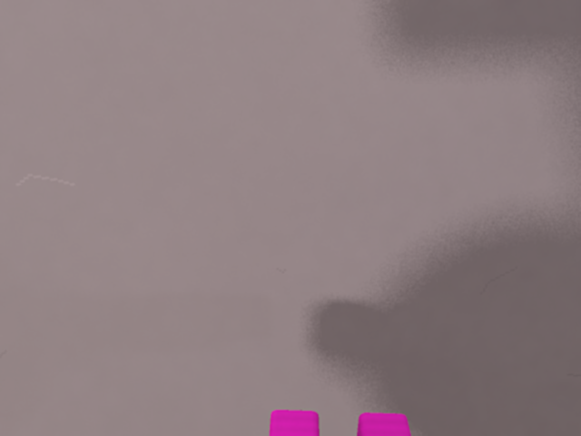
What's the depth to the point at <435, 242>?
Roughly 135 mm.
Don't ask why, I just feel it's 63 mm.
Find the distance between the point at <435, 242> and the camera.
I'd say 135 mm.
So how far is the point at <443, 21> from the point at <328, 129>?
Approximately 36 mm.
